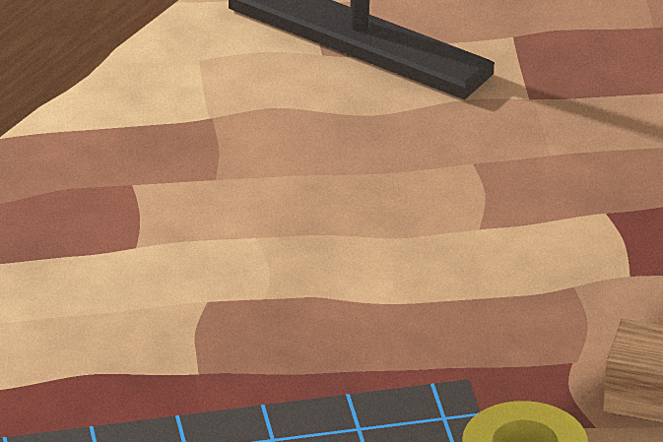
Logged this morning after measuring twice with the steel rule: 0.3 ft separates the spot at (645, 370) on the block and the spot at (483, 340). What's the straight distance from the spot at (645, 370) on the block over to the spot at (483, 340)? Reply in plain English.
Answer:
No need to estimate: it's 0.3 ft.
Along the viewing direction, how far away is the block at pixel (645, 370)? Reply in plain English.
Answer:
5.3 ft.
